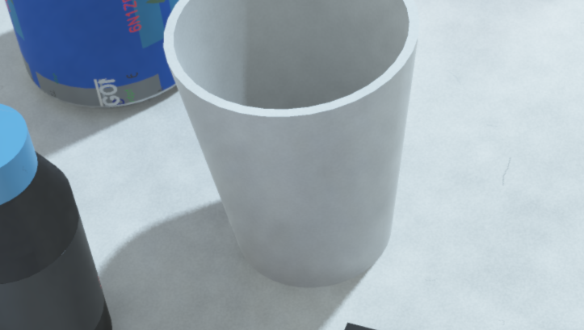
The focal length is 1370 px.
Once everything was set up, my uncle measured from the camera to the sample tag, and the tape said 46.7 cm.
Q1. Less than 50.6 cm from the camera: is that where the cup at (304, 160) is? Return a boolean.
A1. True

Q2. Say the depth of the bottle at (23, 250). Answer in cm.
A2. 39

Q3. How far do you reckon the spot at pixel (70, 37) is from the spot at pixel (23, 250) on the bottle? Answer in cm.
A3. 12.7

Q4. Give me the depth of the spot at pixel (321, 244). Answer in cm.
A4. 43.5

